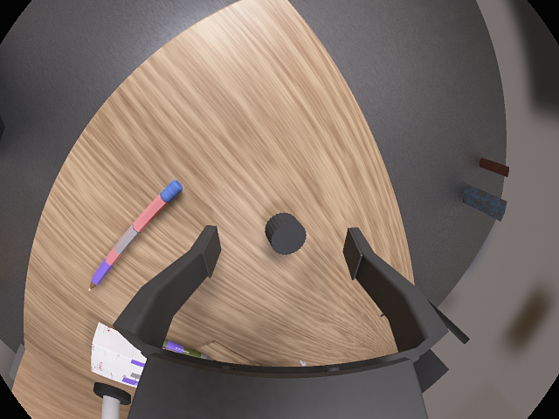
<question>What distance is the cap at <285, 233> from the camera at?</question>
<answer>The depth of the cap at <285, 233> is 5.8 in.</answer>
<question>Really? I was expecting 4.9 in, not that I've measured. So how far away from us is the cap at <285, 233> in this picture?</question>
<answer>The camera is separated from the cap at <285, 233> by 5.8 in.</answer>
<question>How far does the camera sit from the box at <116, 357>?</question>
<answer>The box at <116, 357> is at a depth of 4.9 in.</answer>
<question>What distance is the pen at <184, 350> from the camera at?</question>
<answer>The distance from the camera to the pen at <184, 350> is 7 in.</answer>
